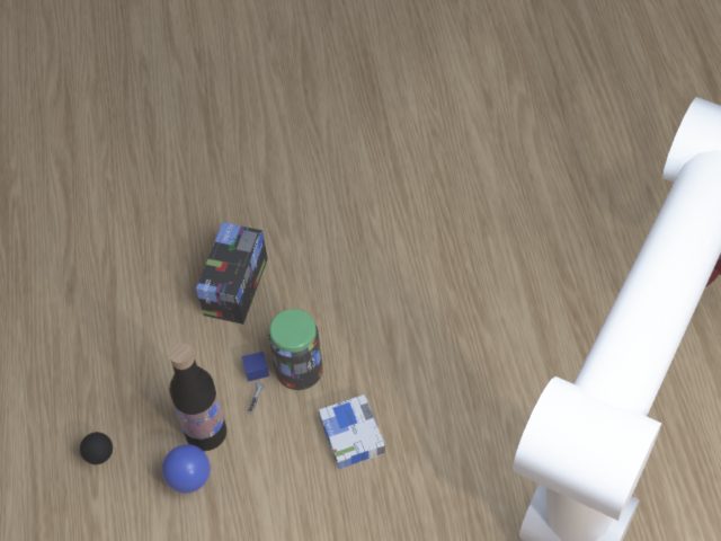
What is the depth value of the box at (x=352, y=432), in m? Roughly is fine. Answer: 1.8
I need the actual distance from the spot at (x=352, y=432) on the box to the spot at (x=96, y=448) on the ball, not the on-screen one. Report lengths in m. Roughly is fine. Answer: 0.4
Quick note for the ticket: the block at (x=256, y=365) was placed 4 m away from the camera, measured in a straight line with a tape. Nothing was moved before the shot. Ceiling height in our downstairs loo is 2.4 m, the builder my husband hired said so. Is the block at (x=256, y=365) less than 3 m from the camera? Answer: No
